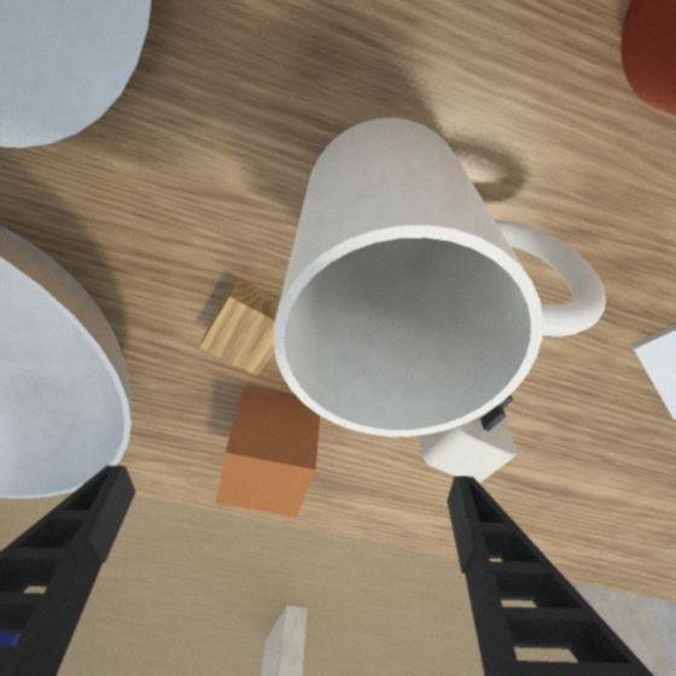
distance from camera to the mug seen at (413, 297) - 8.2 inches
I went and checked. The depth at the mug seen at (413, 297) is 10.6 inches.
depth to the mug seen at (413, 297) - 10.6 inches
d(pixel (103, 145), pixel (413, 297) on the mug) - 8 inches
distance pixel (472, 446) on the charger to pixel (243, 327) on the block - 7.3 inches
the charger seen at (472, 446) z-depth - 12.9 inches
